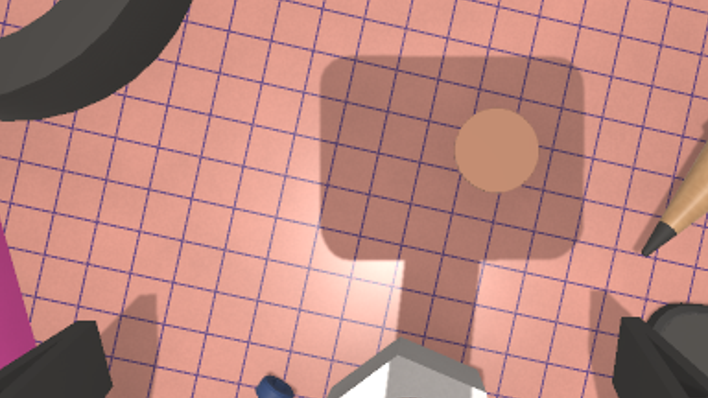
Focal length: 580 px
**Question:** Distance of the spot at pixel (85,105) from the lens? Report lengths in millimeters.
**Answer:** 161

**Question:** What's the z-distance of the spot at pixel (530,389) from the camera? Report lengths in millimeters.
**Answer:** 148

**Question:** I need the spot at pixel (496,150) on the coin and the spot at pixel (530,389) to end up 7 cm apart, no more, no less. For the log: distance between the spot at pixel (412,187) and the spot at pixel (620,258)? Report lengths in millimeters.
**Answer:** 59

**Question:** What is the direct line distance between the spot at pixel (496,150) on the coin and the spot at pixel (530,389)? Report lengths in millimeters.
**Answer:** 64

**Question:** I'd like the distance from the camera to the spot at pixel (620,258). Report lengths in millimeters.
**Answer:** 146

